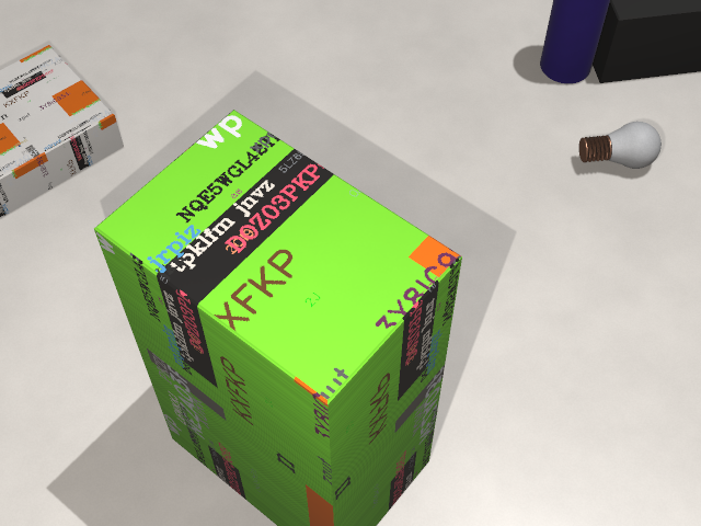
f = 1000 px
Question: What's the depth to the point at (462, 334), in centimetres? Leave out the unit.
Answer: 48.6

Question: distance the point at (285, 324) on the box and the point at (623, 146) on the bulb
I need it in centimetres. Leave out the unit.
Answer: 29.3

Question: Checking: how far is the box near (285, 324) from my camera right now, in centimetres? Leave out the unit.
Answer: 29.7

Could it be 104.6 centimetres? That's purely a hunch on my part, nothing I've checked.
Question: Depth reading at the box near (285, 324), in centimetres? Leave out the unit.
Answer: 29.7

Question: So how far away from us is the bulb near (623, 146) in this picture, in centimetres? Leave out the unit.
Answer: 52.6

